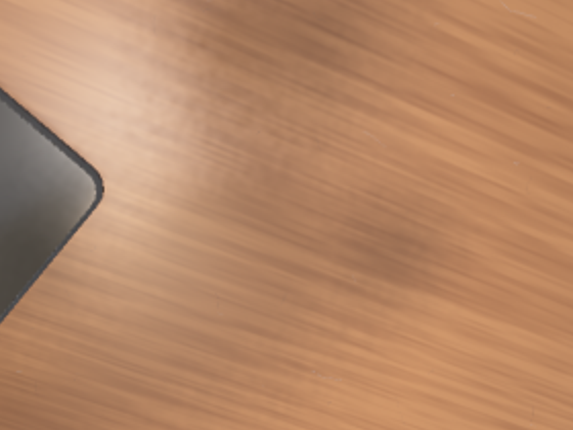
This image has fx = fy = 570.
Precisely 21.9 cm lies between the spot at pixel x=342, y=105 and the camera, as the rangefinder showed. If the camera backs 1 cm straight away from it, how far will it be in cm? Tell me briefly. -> That would be 22.9 cm.
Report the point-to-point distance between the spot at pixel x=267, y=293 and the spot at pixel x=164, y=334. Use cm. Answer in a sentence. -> A string stretched from the spot at pixel x=267, y=293 to the spot at pixel x=164, y=334 would measure 4.5 cm.
